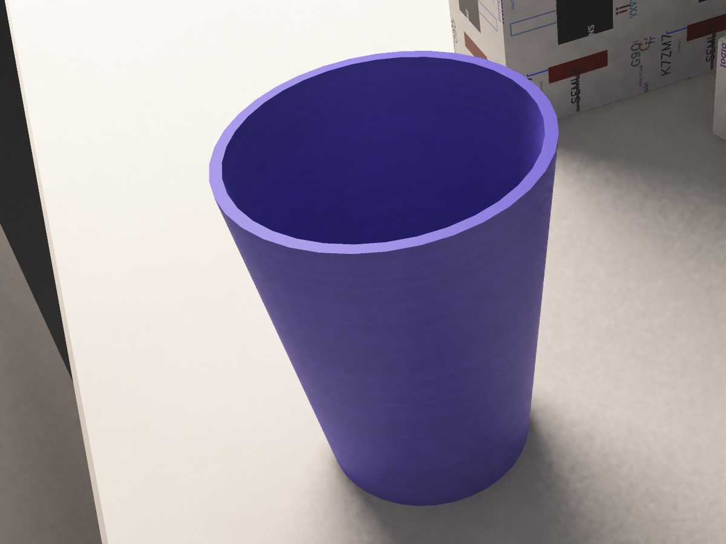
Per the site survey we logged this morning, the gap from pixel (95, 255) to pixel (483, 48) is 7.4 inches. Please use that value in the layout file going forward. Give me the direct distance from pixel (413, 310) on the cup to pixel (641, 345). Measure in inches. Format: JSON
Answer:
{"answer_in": 5.3}
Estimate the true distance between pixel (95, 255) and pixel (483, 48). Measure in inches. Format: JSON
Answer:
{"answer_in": 7.4}
